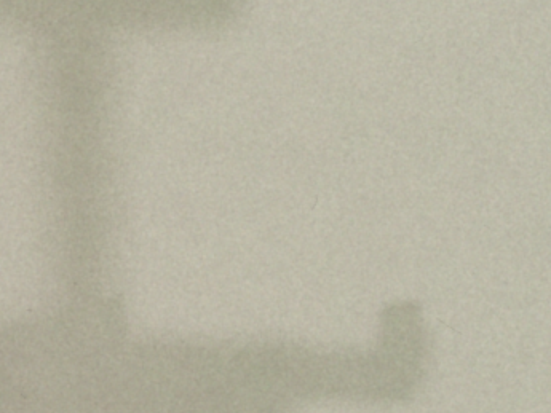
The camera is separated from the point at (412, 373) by 19.1 cm.
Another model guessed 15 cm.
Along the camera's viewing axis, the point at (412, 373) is 19.1 cm out.
